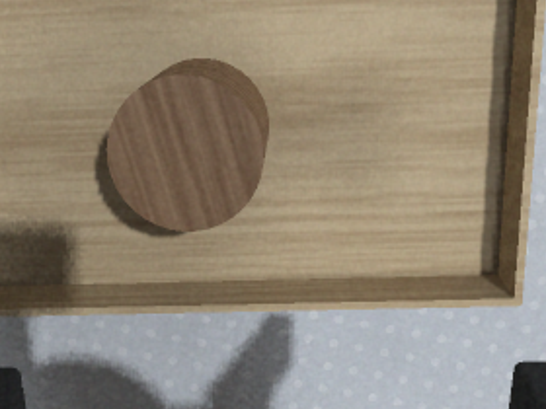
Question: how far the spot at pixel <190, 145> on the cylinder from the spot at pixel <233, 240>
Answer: Approx. 2.6 inches

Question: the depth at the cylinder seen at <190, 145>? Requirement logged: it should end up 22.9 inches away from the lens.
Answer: Approx. 9.5 inches

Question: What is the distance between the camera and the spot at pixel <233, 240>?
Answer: Approx. 11.8 inches

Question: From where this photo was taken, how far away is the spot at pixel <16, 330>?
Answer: Approx. 12.4 inches

